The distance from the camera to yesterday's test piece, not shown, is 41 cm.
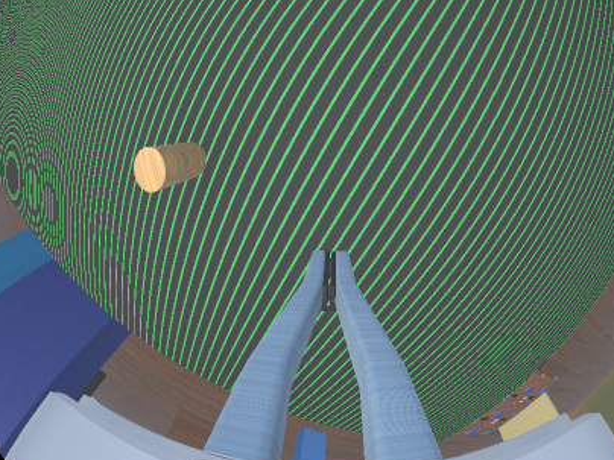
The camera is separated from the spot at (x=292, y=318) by 7.8 cm.
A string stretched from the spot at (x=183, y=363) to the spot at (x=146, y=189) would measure 24 cm.
